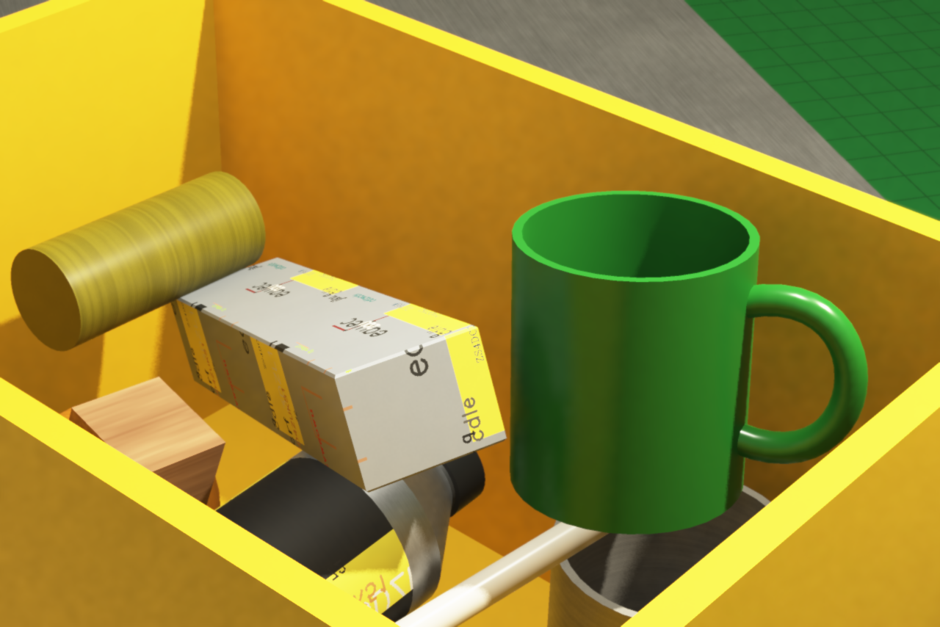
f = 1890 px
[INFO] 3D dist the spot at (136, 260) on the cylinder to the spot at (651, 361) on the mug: 21.3 cm.
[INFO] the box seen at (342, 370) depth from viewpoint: 53.8 cm.
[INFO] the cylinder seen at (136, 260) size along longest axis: 9.7 cm.
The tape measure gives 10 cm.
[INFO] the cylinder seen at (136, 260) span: 10 cm.
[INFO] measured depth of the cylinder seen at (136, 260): 69.3 cm.
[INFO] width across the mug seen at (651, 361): 11 cm.
